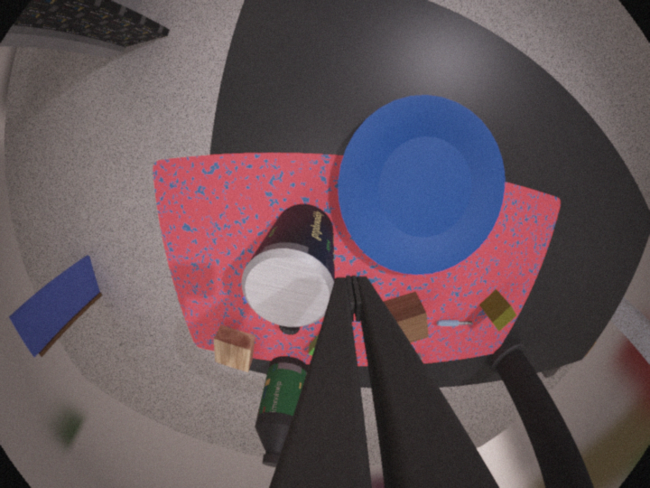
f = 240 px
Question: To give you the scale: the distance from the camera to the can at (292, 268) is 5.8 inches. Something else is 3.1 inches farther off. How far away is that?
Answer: 8.9 inches

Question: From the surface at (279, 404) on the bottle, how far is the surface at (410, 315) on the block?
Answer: 8.4 inches

